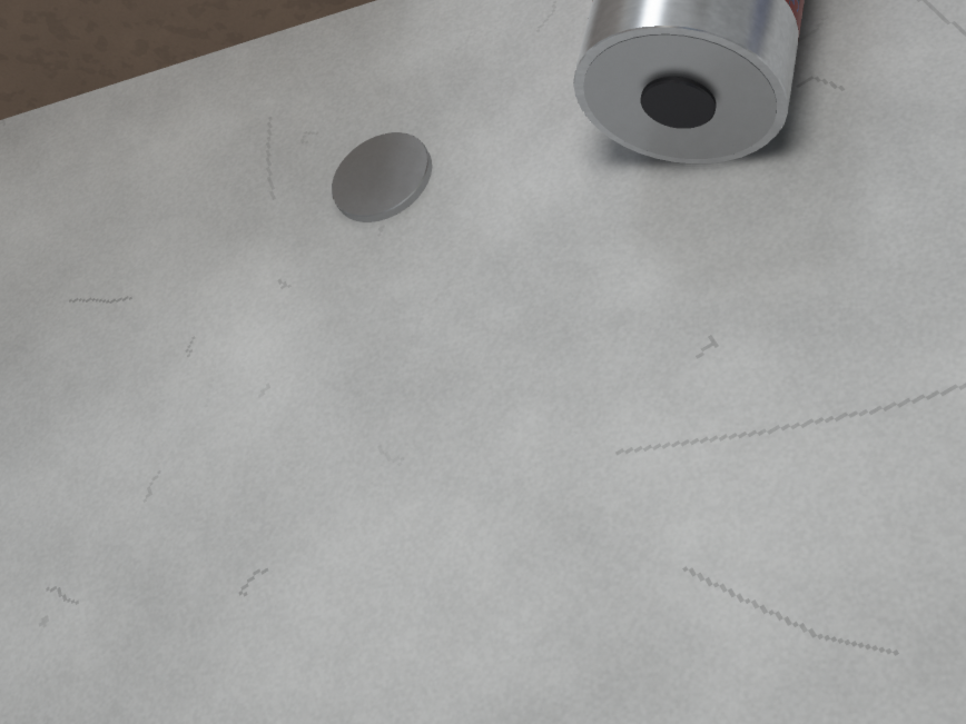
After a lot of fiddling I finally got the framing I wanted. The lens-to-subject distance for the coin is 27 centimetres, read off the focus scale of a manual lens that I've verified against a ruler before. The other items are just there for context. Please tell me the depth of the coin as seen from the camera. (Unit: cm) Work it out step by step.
Distance from the camera = 27.0 cm, as given
There's nothing to calculate: the depth is 27.0 cm.
